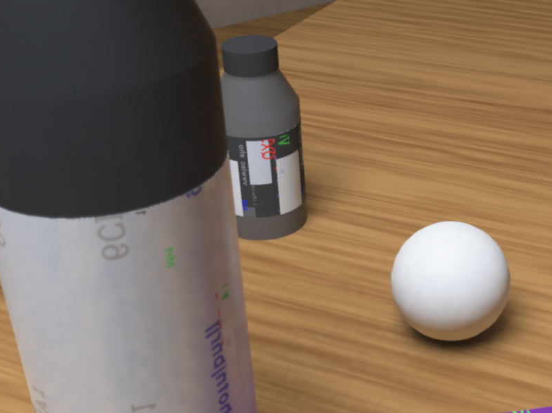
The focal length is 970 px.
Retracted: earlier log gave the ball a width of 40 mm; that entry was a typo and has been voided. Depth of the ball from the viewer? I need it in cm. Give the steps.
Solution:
Real size ≈ 5.5 cm
Opposite edges: (391, 281), (509, 281)
Size in the image = 509 - 391 = 118 px
Distance from the camera = focal length · real size / size in the image = 970 · 5.5 / 118 = 45.2 cm
